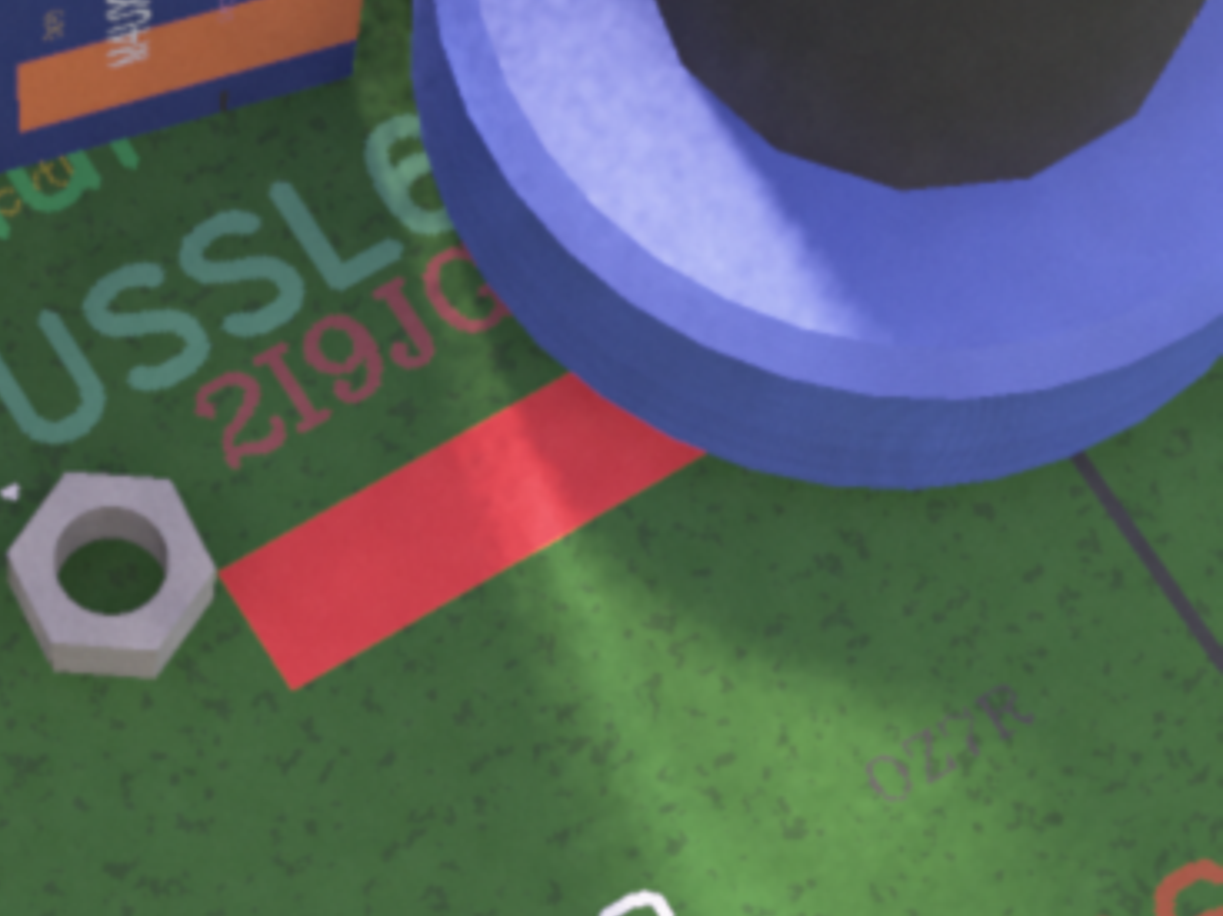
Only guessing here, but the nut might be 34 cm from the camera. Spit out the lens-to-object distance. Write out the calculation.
True size: about 2.2 cm
Edge pixels: (7, 567), (210, 582)
Apparent size = sqrt((210 - 7)^2 + (582 - 567)^2) = 204 px
Focal length: about 4270 px
Distance from the camera = focal length * true size / apparent size = 4270 * 2.2 / 204 = 46.0 cm
